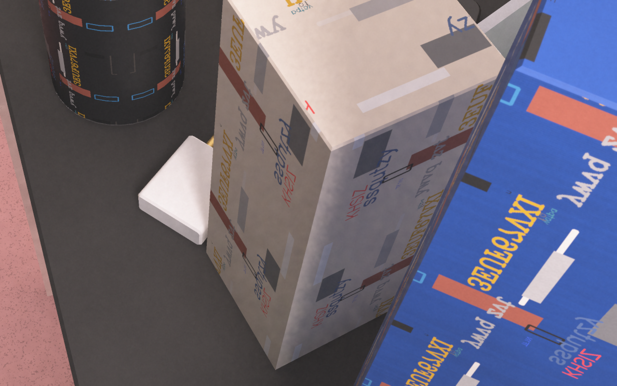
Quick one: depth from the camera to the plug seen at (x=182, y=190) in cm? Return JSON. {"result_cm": 50.4}
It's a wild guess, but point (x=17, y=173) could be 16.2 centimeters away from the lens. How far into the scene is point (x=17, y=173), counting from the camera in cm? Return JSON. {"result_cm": 104.4}
